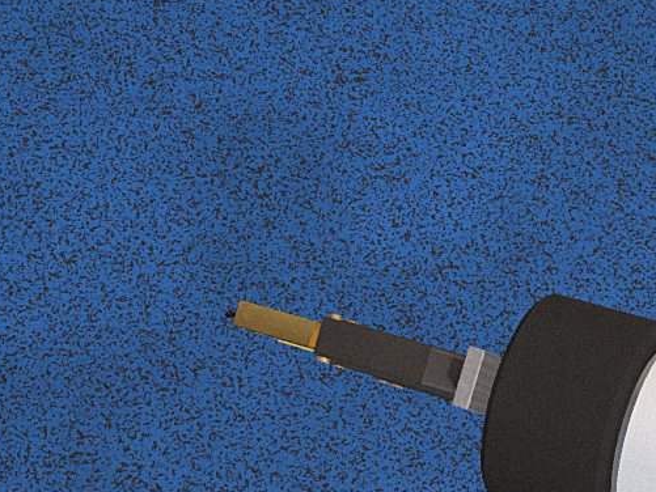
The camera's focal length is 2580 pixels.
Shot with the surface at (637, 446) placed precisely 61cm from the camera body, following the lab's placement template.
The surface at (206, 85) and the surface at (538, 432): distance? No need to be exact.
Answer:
93cm
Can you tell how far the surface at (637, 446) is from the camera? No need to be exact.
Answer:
61cm
